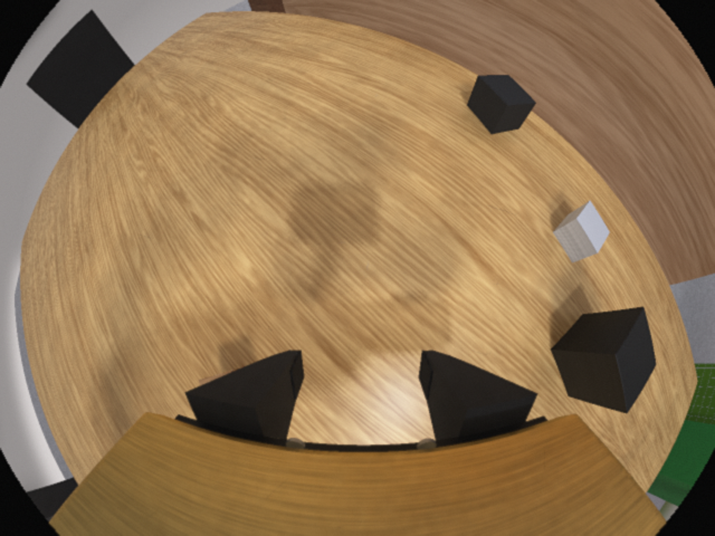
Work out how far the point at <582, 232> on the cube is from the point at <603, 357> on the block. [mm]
101 millimetres
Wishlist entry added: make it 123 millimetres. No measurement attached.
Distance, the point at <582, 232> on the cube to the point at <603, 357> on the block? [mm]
101 millimetres
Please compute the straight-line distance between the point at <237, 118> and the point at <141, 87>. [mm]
412 millimetres
